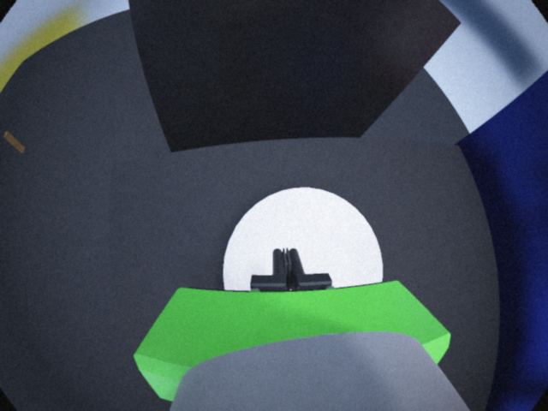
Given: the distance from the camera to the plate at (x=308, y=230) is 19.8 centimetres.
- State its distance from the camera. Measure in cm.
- 19.8 centimetres
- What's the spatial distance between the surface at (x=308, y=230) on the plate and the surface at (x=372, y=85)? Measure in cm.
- 53.5 centimetres
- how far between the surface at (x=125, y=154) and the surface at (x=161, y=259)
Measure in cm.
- 99.9 centimetres
